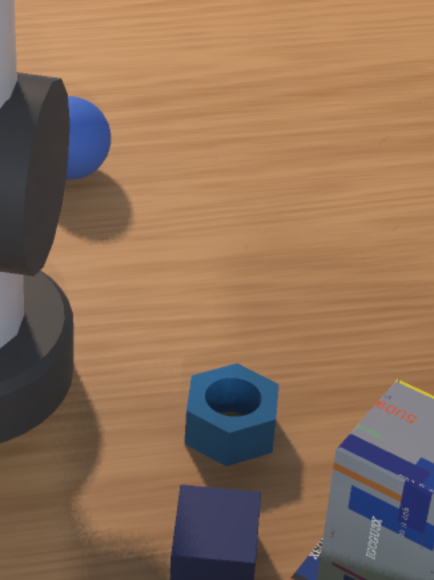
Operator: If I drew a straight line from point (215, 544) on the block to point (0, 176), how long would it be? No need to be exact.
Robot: 16 cm
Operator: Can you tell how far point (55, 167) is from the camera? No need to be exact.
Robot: 66 cm
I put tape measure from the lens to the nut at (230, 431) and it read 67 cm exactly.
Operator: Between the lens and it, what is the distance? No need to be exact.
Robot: 67 cm
